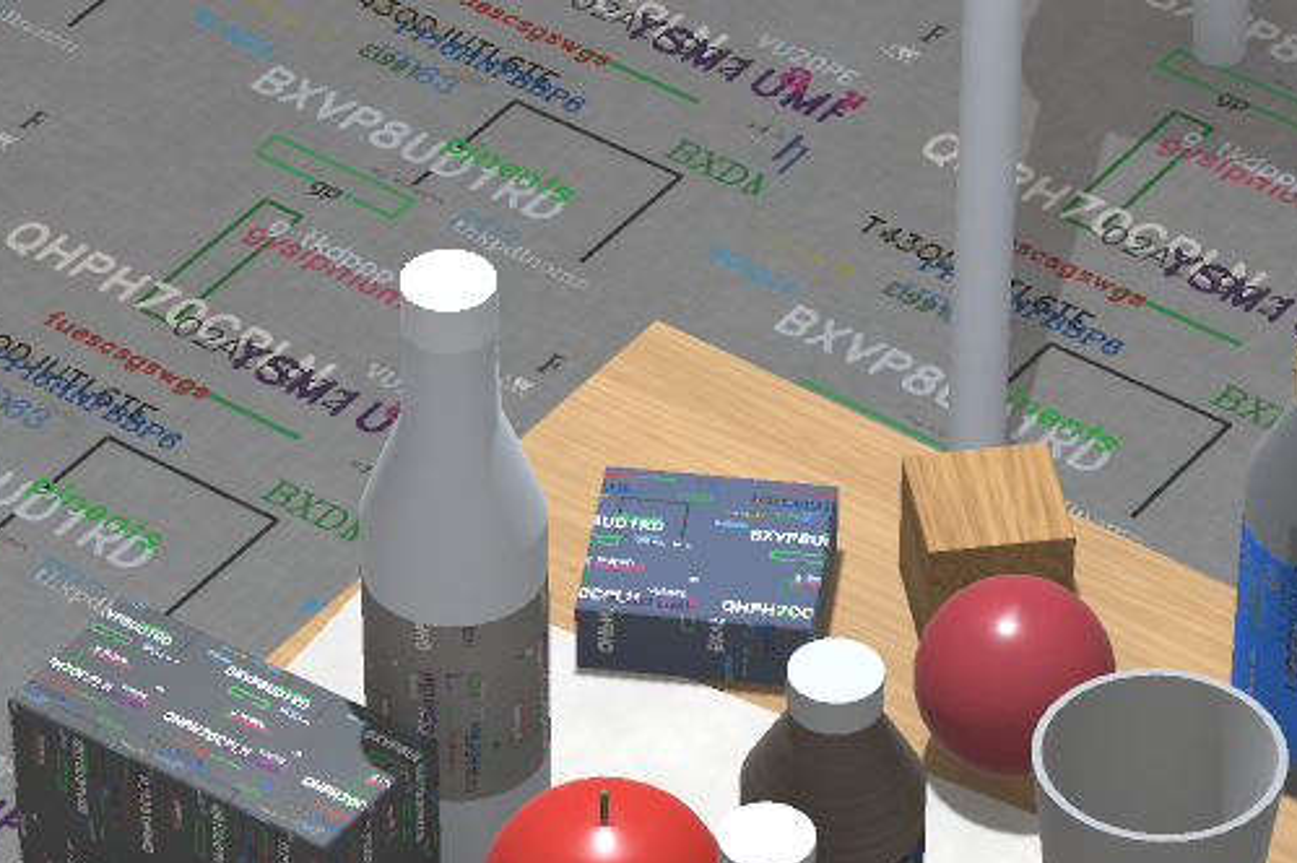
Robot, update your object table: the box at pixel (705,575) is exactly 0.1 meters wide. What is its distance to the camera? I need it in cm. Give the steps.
Physical size = 10.0 cm (your figure)
Opposite edges: (587, 565), (828, 587)
Apparent size = √((828 - 587)² + (587 - 565)²) = 242 px
Focal length ≈ 7700 px
Depth = focal length × physical size / apparent size = 7700 × 10.0 / 242 = 318.2 cm
